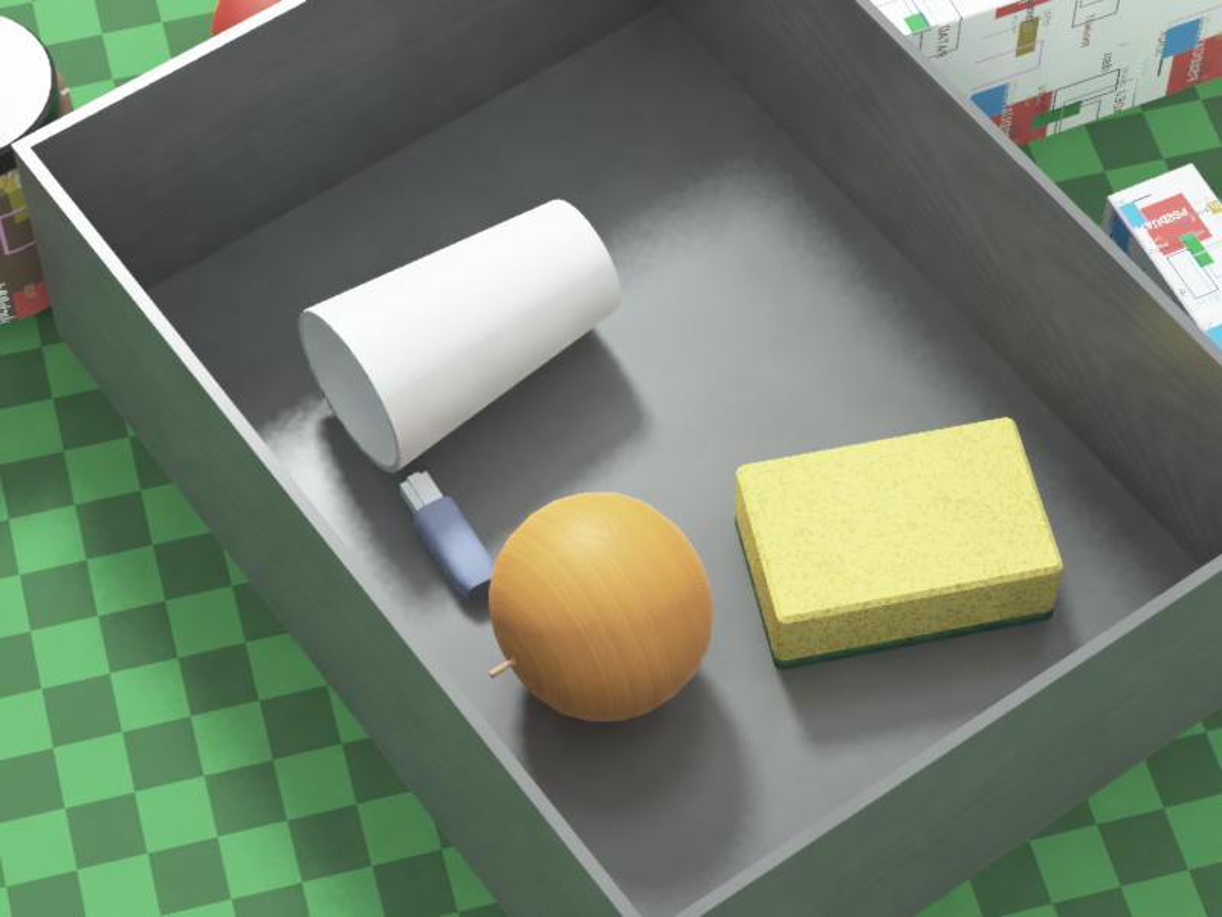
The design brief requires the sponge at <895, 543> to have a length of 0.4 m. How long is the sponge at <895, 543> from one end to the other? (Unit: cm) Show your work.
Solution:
Depth ≈ 123.9 cm
Endpoints: (748, 570), (1045, 514)
Size in the image = √((1045 - 748)² + (570 - 514)²) = 302 px
Focal length ≈ 3340 px
Physical size = depth · size in the image / focal length = 123.9 · 302 / 3340 = 11.2 cm
